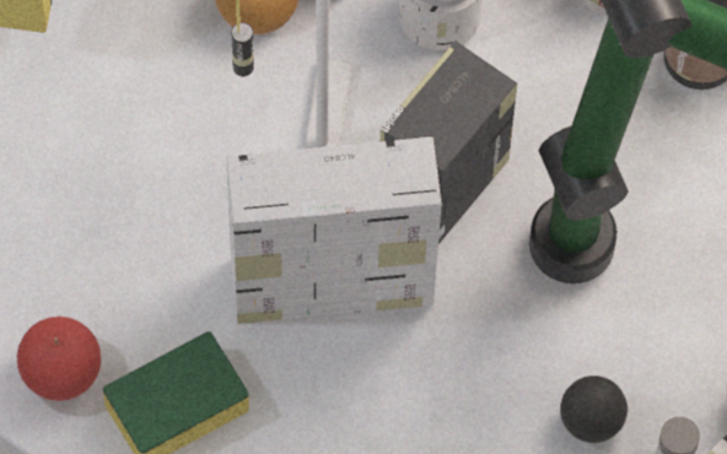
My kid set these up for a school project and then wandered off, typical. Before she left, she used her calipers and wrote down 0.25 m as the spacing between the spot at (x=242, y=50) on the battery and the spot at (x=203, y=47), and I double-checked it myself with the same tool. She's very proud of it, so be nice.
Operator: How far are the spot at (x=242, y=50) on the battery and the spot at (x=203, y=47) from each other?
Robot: 0.25 m.
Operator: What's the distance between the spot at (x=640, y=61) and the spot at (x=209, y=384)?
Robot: 0.59 m.
